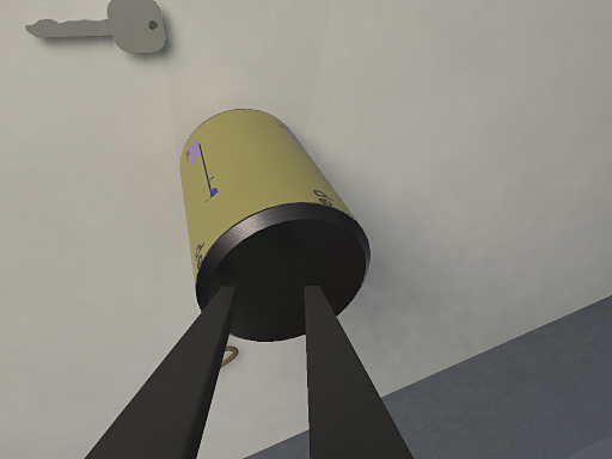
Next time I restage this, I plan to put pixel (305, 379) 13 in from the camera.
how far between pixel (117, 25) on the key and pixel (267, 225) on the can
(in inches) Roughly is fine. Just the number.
5

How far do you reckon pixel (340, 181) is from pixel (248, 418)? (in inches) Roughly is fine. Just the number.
11

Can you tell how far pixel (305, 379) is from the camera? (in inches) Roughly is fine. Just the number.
16

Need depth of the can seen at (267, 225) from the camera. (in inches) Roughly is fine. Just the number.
5

